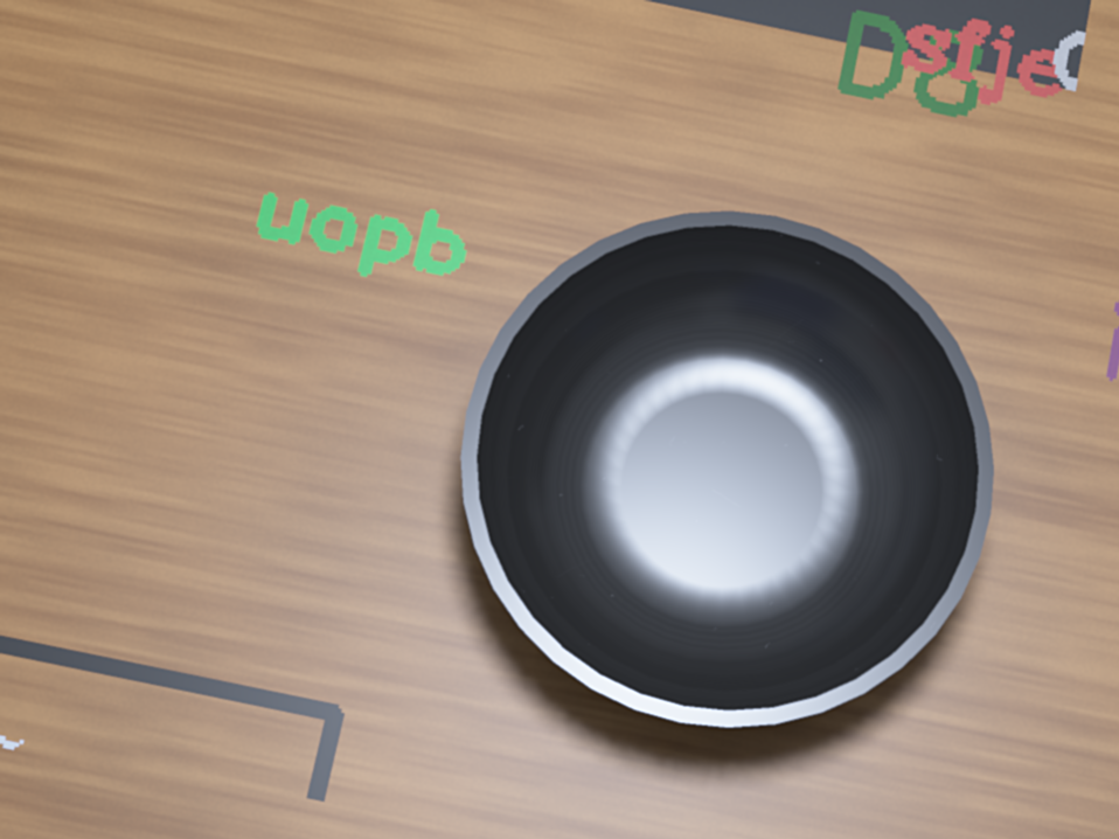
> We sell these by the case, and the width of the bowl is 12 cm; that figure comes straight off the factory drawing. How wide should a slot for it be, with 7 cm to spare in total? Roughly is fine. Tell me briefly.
It works out to 19 cm.
